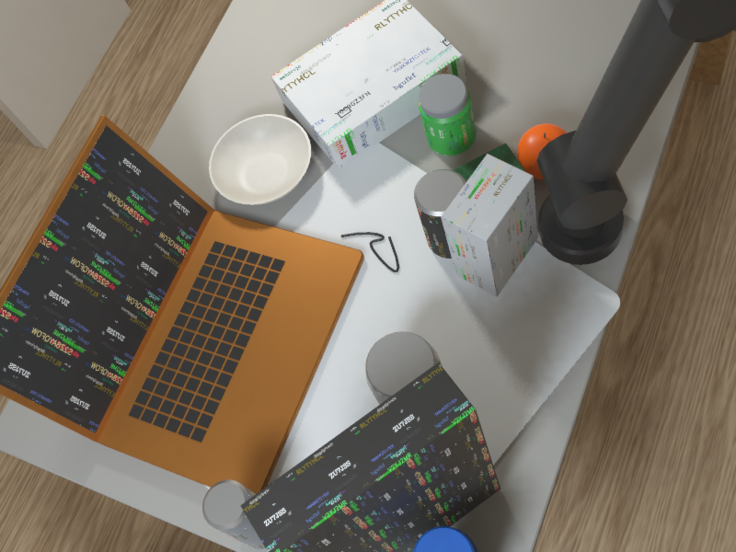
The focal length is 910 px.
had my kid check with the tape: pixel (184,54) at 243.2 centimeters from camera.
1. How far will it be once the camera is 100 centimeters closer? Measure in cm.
143.2
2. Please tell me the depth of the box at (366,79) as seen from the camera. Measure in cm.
126.6
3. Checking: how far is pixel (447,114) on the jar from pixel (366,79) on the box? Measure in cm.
15.5
